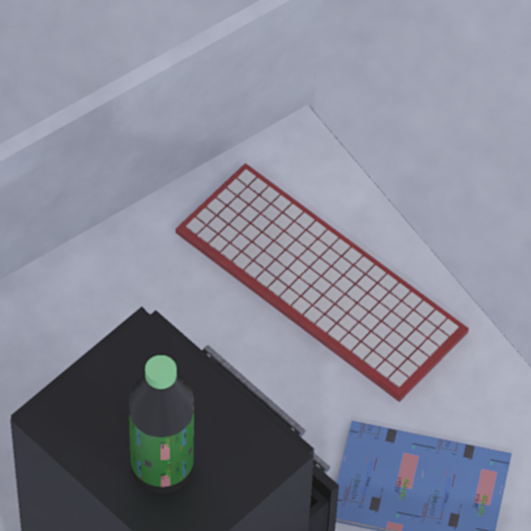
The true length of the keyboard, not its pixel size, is 1.2 ft.
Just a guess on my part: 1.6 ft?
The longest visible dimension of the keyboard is 1.2 ft.
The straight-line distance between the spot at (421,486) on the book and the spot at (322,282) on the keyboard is 1 ft.
